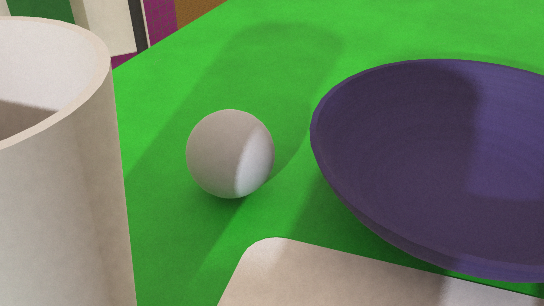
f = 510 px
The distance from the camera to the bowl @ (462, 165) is 26.4 cm.
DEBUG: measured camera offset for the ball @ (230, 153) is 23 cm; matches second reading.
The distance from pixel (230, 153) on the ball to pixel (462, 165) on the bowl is 12.7 cm.
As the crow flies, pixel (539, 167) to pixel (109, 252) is 22.1 cm.
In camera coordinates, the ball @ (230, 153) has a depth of 23 cm.
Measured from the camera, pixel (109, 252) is 14.4 cm away.
